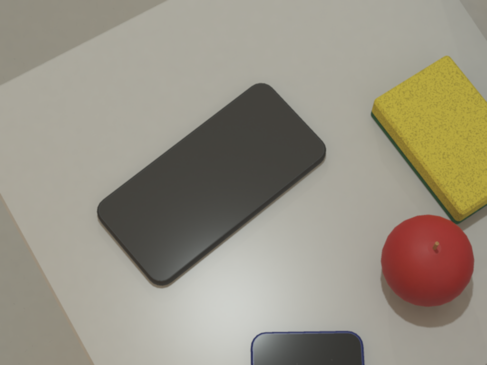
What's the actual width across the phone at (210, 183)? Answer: 7.7 centimetres
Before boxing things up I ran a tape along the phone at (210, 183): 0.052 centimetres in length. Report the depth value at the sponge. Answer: 77.7 centimetres
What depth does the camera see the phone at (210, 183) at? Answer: 78 centimetres
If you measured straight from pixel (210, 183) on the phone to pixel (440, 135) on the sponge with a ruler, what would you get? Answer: 16.5 centimetres
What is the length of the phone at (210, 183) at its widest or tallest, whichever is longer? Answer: It looks closer to 15.9 centimetres, so I'd double-check that 0.052 centimetres.
